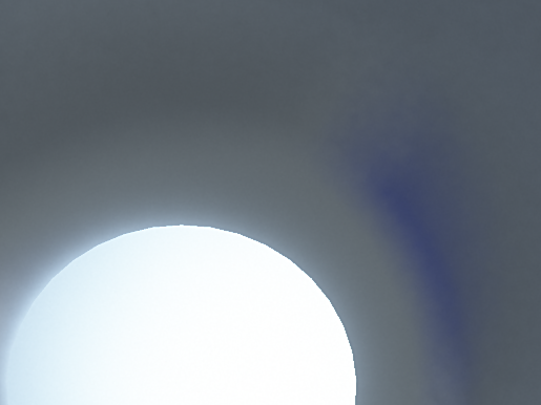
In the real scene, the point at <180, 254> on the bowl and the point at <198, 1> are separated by 5 cm, point to point.
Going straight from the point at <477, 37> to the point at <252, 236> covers 6 cm.
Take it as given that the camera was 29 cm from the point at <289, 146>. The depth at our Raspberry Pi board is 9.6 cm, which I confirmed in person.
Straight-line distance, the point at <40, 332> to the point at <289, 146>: 5 cm.
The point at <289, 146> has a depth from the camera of 29 cm.
